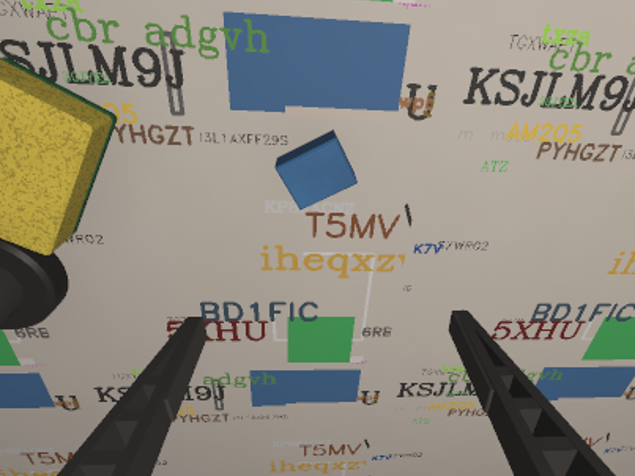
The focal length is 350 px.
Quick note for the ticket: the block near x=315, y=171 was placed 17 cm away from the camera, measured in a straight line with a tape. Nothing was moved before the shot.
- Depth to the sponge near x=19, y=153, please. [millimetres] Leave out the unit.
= 156
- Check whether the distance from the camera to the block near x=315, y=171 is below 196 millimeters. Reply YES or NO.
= YES
